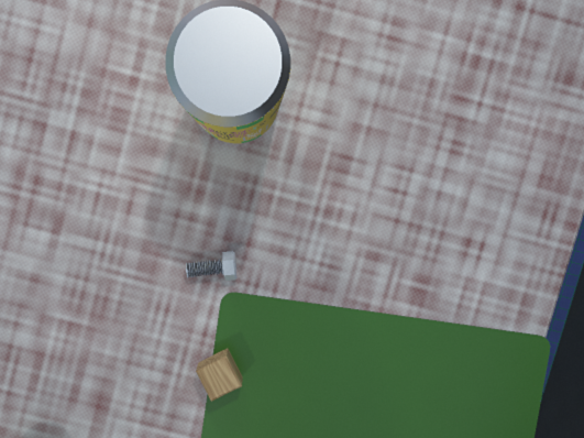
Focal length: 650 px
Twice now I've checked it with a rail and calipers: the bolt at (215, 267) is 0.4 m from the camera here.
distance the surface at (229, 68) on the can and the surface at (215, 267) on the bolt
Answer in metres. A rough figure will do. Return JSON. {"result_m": 0.16}
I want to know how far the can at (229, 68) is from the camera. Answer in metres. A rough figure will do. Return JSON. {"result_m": 0.27}
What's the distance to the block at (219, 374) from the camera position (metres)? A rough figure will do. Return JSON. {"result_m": 0.39}
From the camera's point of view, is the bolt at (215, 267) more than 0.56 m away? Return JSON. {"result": false}
